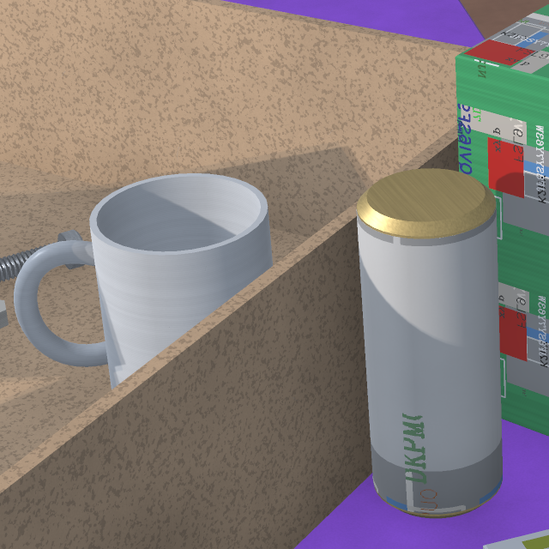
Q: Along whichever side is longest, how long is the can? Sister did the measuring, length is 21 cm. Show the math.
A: True size = 21.0 cm (given)
So the length is 21.0 cm.
